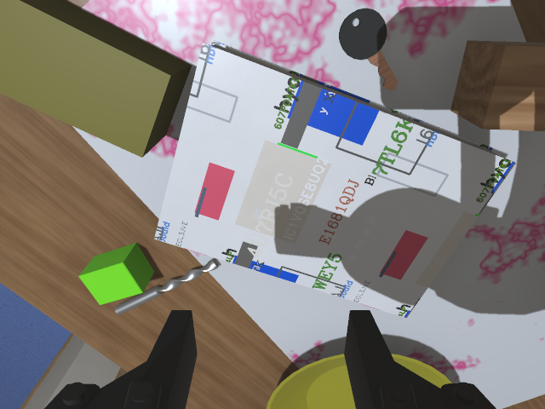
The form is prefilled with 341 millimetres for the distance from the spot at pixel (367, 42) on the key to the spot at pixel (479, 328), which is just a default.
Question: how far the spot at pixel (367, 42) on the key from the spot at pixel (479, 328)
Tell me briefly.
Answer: ~226 millimetres

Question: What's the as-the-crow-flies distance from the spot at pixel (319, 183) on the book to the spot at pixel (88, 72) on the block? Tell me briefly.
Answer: approx 125 millimetres

